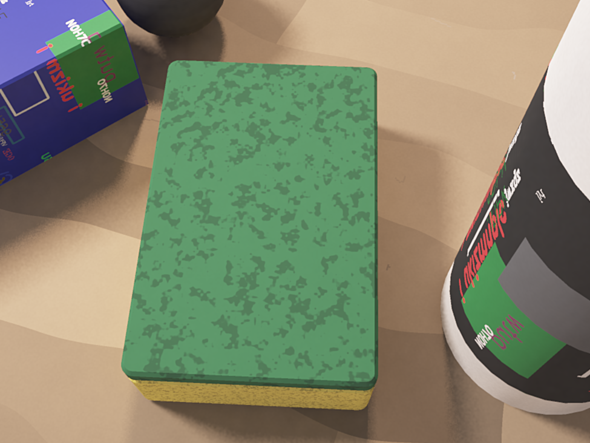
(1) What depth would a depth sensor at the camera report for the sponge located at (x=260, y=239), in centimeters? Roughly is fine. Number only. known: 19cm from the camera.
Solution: 19
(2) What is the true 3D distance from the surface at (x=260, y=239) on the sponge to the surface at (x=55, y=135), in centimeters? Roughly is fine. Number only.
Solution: 8
